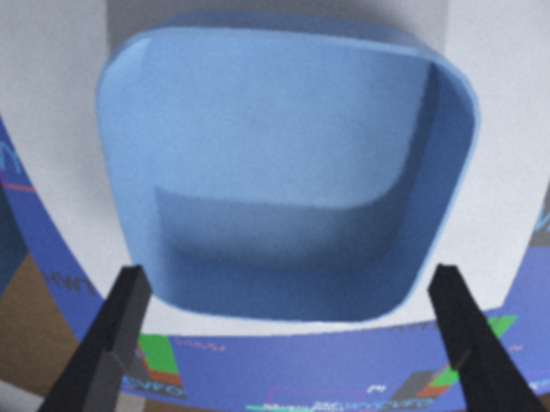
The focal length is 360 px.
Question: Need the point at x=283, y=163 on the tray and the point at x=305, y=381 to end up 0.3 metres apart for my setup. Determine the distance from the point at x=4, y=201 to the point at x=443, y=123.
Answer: Straight line: 0.718 metres.

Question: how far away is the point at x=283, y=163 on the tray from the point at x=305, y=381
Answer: Close to 0.291 metres.

